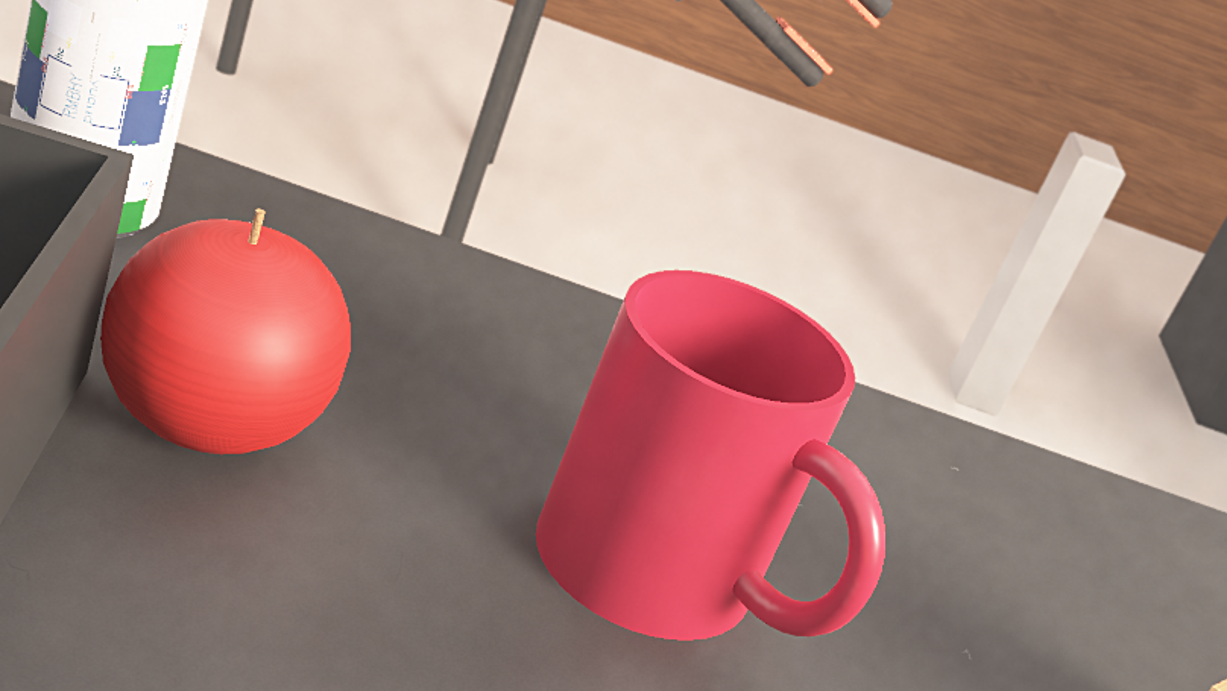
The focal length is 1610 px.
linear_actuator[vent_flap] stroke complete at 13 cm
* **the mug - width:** 9 cm.
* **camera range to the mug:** 44 cm.
